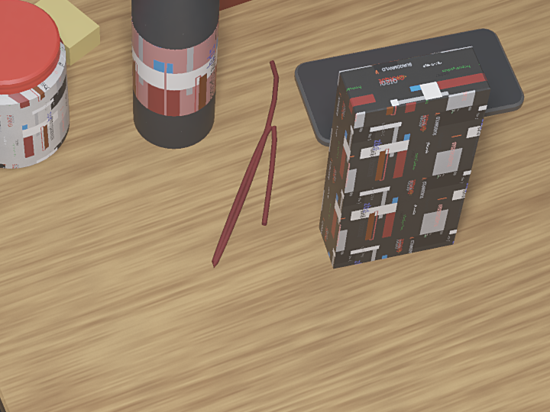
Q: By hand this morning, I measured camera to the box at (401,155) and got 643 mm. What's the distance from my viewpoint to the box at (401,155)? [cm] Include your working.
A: Distance from the camera = 64.3 cm, as given
So the depth is 64.3 cm.
